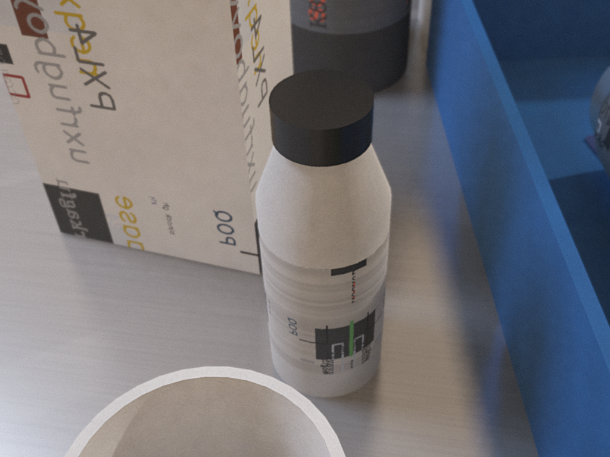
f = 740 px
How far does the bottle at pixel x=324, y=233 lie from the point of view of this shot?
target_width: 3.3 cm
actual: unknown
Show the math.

Physical size ~ 4.1 cm
Edges: (258, 233), (389, 233)
Apparent size = 389 - 258 = 131 px
Depth = focal length * physical size / apparent size = 740 * 4.1 / 131 = 23.2 cm
